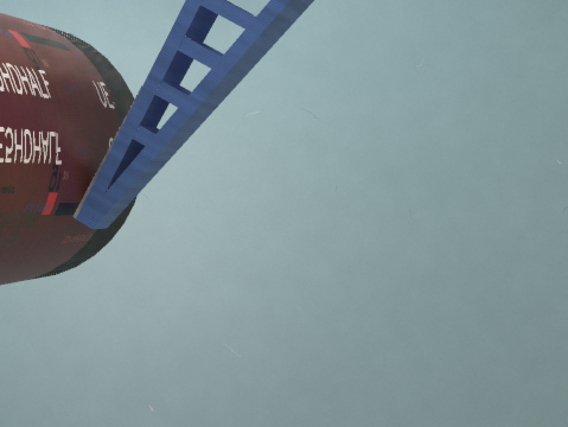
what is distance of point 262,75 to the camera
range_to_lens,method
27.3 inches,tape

27.3 inches.

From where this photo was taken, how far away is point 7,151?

10.4 inches.

